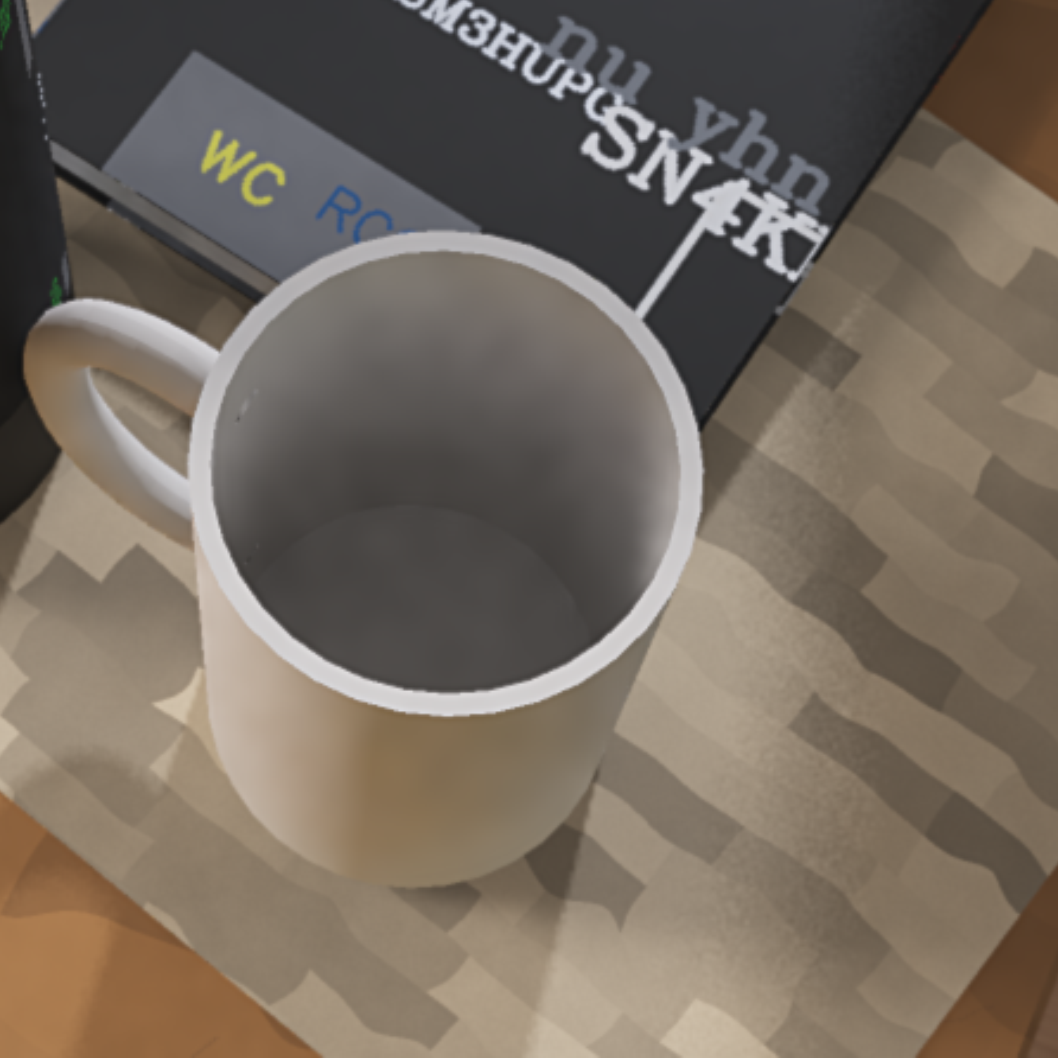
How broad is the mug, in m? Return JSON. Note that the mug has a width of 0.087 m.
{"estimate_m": 0.087}

